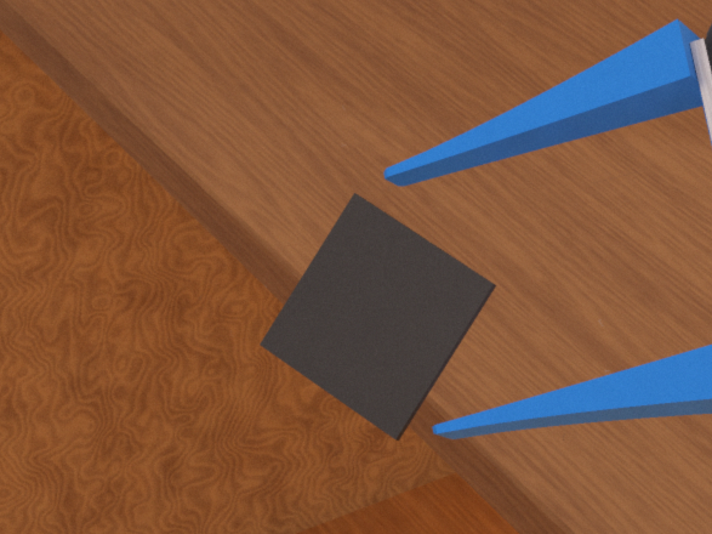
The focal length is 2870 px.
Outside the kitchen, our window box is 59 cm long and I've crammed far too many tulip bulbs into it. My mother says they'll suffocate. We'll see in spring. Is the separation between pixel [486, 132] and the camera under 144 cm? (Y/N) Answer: Y
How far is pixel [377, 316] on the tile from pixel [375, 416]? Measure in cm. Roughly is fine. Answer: 4 cm
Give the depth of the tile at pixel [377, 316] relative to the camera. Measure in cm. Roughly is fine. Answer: 100 cm
